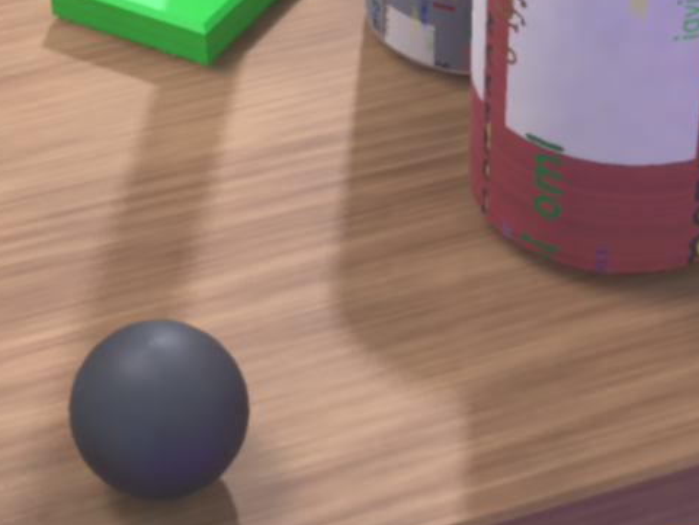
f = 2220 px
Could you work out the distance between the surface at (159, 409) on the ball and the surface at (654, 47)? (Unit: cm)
14.8 centimeters
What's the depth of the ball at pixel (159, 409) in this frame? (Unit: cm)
50.5 centimeters
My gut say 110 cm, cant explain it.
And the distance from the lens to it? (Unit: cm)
50.5 centimeters
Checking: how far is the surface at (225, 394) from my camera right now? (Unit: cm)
51.4 centimeters
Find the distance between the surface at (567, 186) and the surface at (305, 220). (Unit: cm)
8 centimeters
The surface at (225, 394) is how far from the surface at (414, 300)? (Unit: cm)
8.9 centimeters
